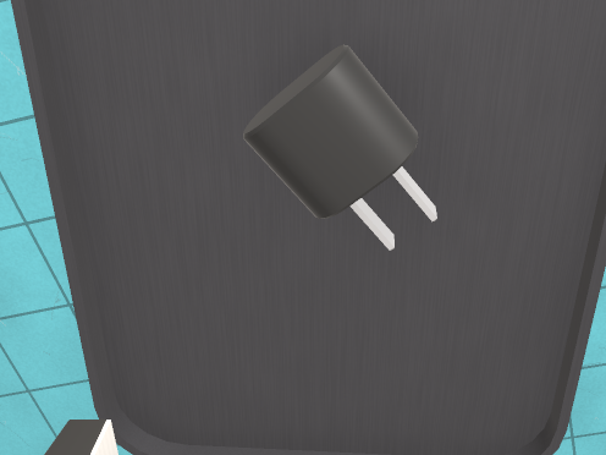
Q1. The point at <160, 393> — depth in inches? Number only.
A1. 8.1

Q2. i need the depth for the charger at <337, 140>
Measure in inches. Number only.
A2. 5.4

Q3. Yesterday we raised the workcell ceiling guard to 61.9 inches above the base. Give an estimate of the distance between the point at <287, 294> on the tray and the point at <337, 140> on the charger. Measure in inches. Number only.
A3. 2.4

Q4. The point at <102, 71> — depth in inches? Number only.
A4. 6.3

